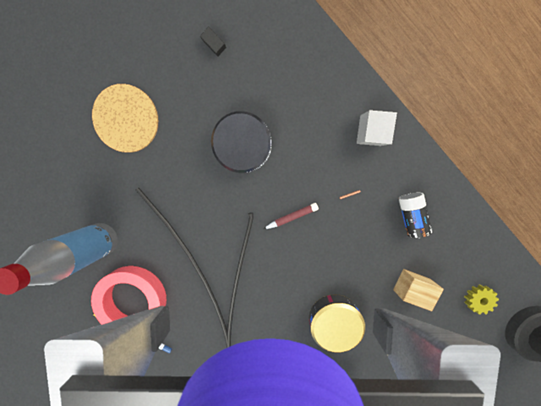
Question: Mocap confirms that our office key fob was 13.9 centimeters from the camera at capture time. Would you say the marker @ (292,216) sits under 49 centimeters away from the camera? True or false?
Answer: true

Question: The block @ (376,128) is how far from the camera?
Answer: Looks like 33.9 centimeters.

